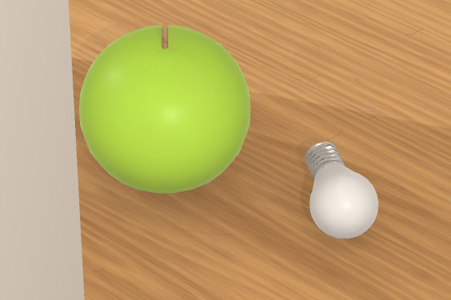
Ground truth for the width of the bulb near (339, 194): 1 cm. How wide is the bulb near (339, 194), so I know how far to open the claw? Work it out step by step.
Physical size ≈ 1.0 cm (as stated)
There's nothing to calculate: the width is 1.0 cm.
